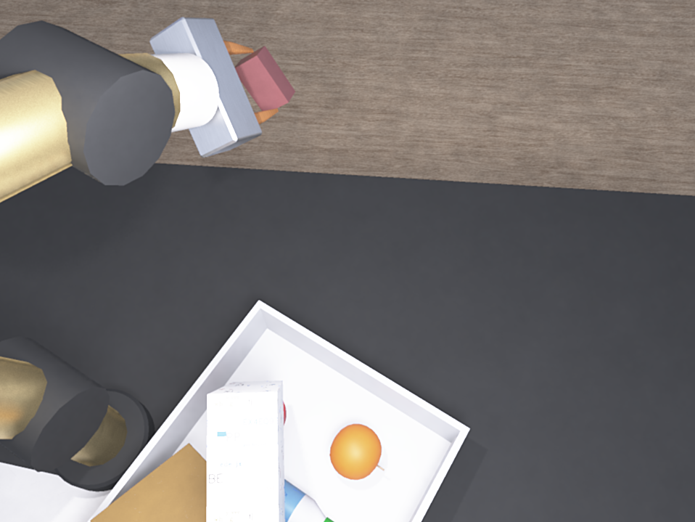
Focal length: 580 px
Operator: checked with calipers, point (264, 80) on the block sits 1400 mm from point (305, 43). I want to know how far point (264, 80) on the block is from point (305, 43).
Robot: Straight line: 1400 mm.
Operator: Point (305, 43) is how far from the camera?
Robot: It's 1937 mm away.
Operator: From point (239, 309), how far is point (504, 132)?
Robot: Straight line: 1218 mm.
